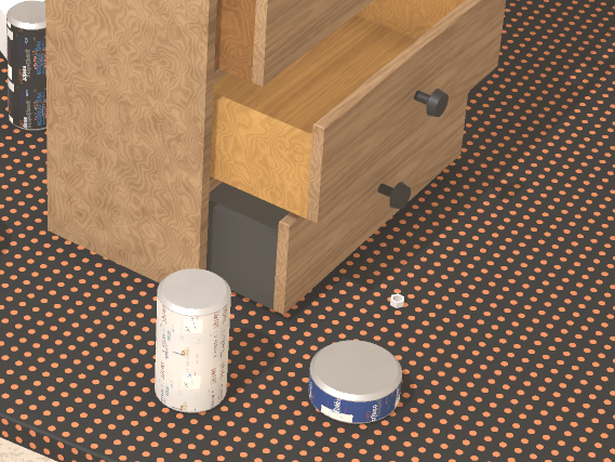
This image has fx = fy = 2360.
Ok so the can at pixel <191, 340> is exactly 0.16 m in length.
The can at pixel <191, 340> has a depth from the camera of 2.52 m.
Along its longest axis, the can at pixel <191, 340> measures 0.16 m.
